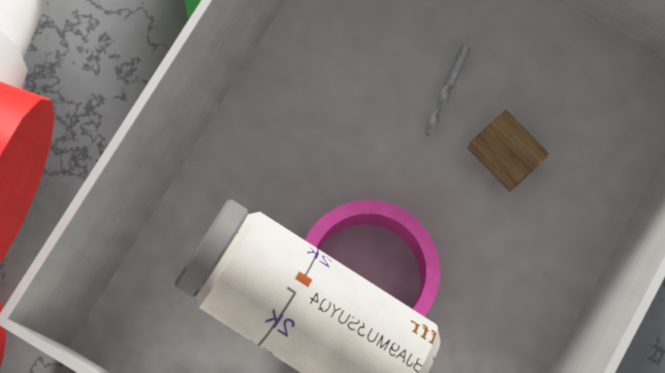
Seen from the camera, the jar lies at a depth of 32.5 inches.
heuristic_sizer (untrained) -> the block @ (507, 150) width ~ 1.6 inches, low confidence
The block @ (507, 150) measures 1.7 inches across.
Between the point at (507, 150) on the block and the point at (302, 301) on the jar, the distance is 9.3 inches.
